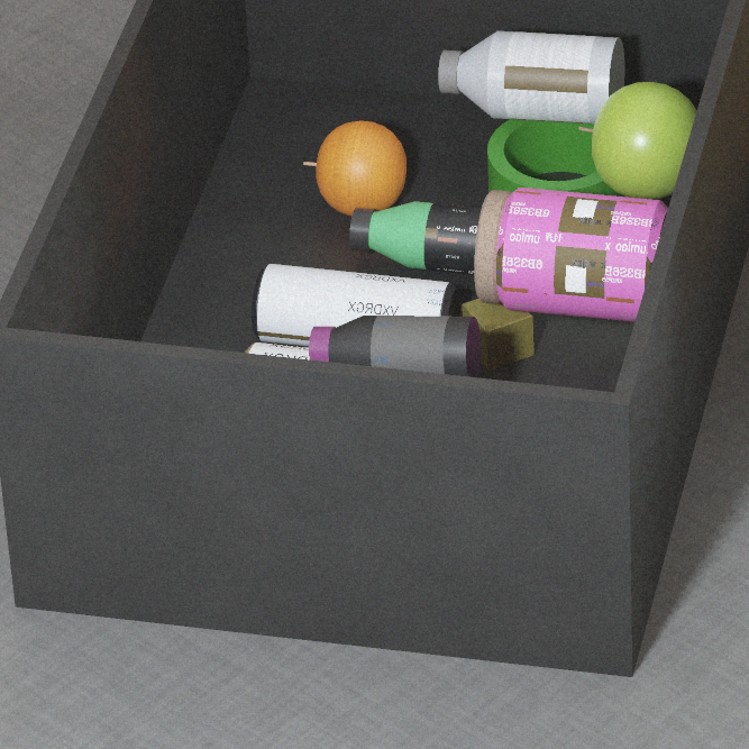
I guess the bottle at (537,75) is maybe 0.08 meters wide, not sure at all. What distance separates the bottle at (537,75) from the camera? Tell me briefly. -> That's 3.5 meters.
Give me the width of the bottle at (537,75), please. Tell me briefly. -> Somewhere near 0.06 meters.
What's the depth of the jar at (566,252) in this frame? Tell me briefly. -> Somewhere near 3.34 meters.
